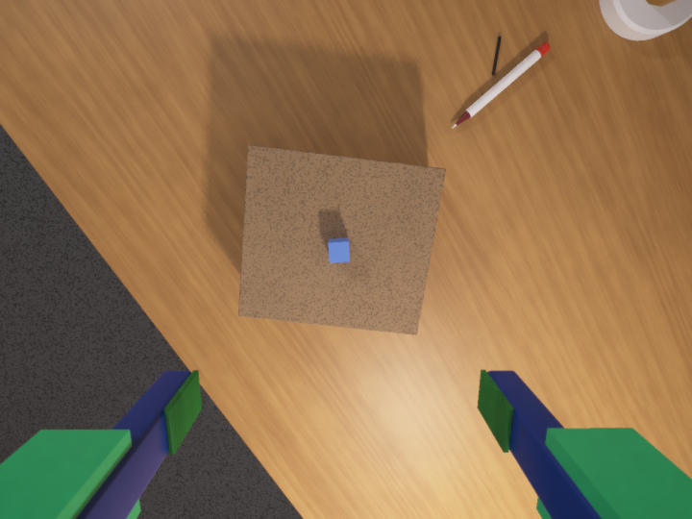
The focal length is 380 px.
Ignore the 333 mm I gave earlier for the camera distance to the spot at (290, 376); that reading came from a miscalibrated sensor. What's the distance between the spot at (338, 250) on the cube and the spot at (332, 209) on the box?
38 mm
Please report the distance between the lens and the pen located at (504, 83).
365 mm
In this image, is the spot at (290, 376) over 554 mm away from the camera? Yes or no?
No
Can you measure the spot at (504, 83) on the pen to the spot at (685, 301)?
325 mm
